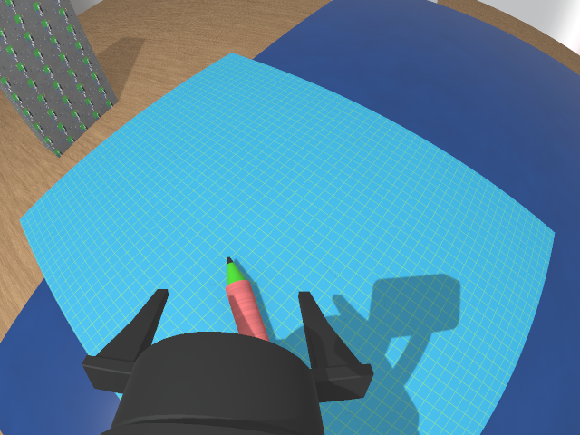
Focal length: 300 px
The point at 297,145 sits 30 centimeters from the camera.
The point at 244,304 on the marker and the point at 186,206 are 11 centimeters apart.
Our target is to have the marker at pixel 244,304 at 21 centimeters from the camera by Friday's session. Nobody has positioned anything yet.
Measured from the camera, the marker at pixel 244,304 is 20 centimeters away.
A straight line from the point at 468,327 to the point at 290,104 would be 29 centimeters long.
